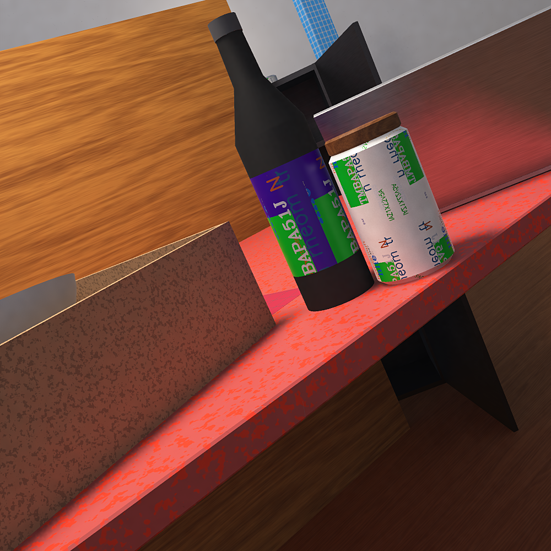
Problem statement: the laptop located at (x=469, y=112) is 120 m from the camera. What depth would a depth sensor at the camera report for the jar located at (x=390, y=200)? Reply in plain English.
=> Looks like 0.569 m.
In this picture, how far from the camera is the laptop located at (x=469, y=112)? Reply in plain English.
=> Roughly 0.754 m. The 120 m figure must have the wrong number or unit.
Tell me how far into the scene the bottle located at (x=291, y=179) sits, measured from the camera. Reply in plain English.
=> Somewhere near 0.595 m.
